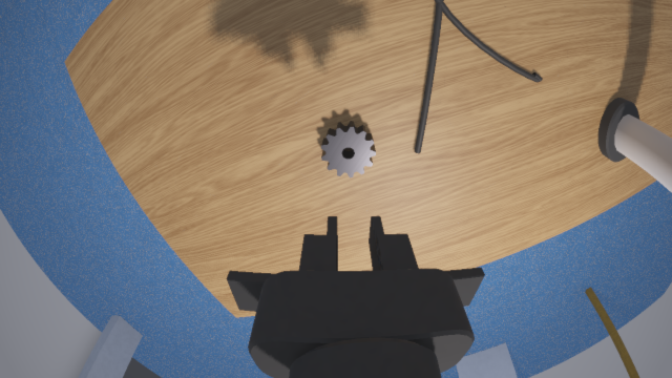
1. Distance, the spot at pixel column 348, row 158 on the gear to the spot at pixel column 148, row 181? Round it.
Looks like 0.27 m.
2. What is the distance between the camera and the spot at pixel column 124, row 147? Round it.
Roughly 0.28 m.
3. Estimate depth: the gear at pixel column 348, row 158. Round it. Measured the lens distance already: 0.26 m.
That's 0.26 m.
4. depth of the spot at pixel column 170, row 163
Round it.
0.29 m.
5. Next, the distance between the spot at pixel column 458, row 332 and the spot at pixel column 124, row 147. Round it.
Straight line: 0.4 m.
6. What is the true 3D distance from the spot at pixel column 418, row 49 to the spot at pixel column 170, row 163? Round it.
0.3 m
